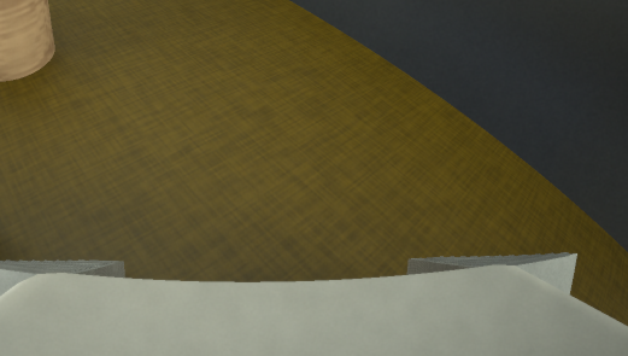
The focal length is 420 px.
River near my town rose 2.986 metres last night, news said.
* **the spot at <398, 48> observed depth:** 0.436 metres
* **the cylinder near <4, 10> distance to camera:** 0.142 metres
